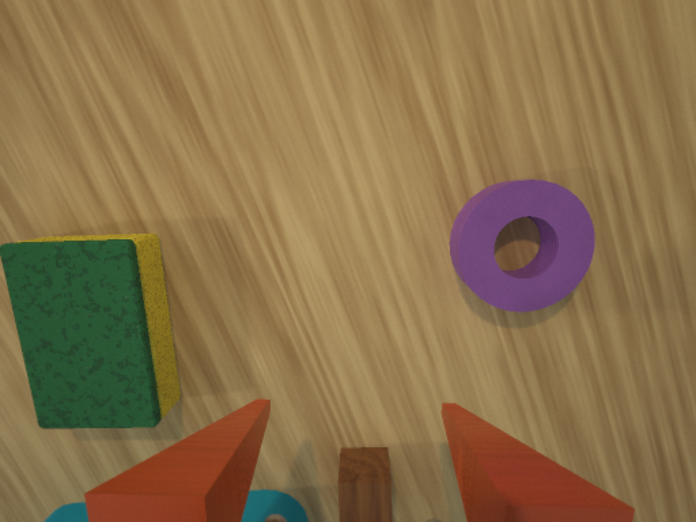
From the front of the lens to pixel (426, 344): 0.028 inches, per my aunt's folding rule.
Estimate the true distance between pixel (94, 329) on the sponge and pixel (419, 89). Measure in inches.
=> 8.2 inches
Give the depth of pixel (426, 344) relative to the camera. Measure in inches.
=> I think there's been a mix-up: it looks like 8.6 inches, not 0.028 inches.
